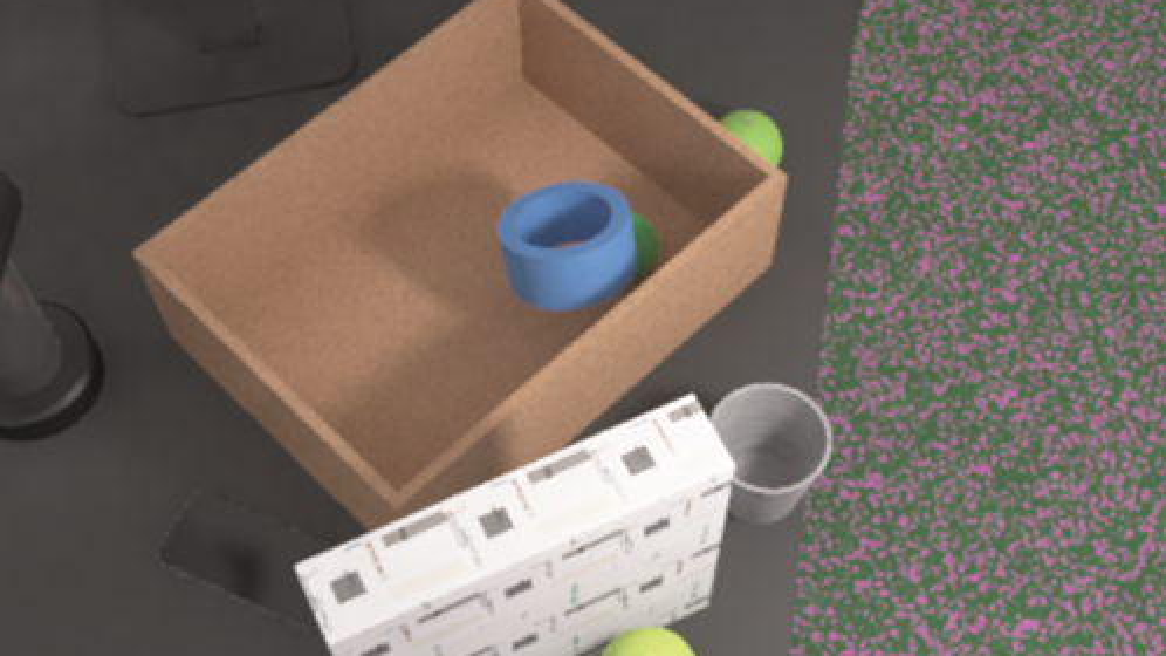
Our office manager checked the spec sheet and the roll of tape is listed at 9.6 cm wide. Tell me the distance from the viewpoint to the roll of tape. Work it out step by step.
Real size ≈ 9.6 cm (from the question)
Edge pixels: (504, 256), (631, 235)
Size in pixels = √((631 - 504)² + (256 - 235)²) = 129 px
Focal length ≈ 1490 px
Distance = focal length · real size / size in pixels = 1490 · 9.6 / 129 = 110.9 cm
